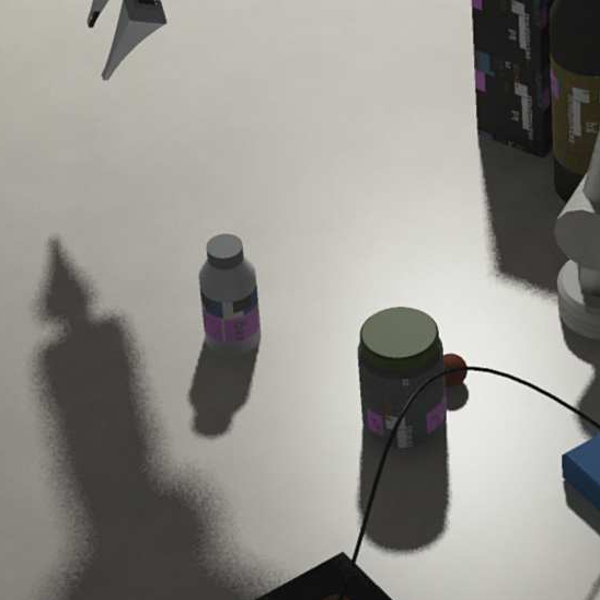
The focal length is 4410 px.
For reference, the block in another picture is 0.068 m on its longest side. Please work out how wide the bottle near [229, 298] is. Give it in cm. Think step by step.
Distance ≈ 363.6 cm
Endpoints: (200, 297), (256, 292)
Size in pixels = √((256 − 200)² + (297 − 292)²) = 56 px
Physical size = distance × size in pixels ÷ focal length = 363.6 × 56 ÷ 4410 = 4.6 cm
